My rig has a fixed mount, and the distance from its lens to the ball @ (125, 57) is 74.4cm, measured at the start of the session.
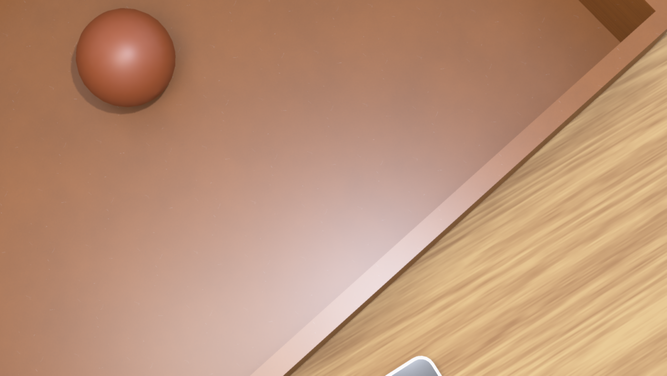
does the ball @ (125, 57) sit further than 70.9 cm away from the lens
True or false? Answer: True
